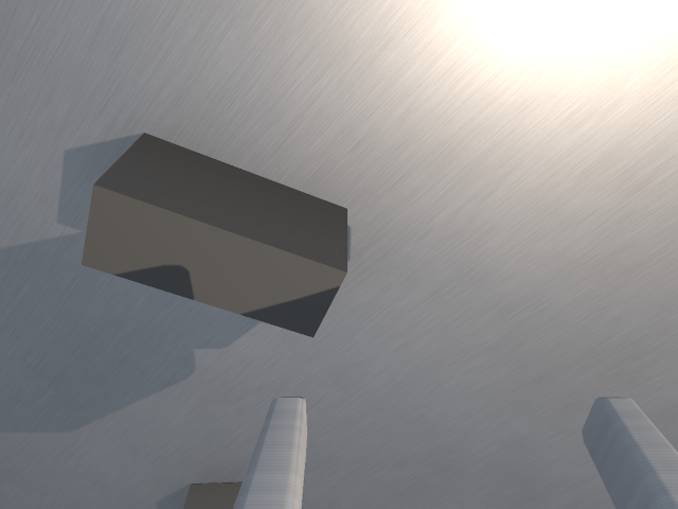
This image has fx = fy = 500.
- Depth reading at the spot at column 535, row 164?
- roughly 193 millimeters
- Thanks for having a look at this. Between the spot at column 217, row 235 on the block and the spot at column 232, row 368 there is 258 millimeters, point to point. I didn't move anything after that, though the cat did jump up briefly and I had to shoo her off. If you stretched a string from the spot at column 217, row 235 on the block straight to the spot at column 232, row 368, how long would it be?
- 258 millimeters
